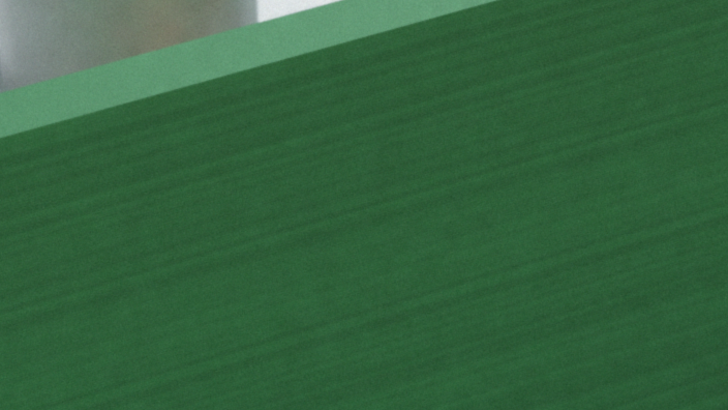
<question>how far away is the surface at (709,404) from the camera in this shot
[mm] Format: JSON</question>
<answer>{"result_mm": 449}</answer>
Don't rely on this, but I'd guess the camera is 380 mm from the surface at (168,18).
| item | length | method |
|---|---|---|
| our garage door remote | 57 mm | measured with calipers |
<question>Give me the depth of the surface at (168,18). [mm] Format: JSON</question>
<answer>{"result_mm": 590}</answer>
